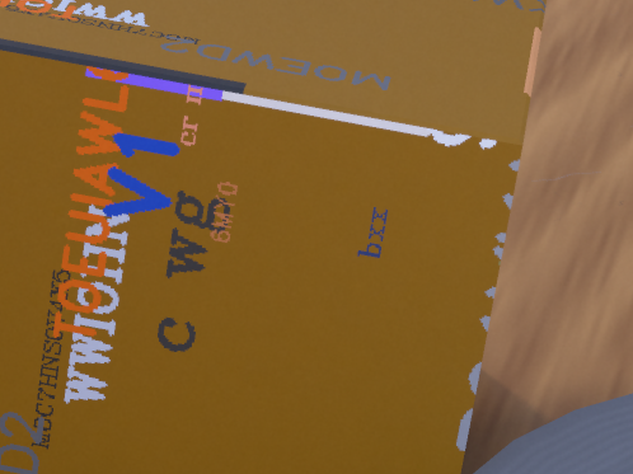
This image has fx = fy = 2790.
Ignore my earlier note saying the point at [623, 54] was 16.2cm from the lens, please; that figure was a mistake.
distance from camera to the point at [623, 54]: 83cm
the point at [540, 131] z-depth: 75.5cm
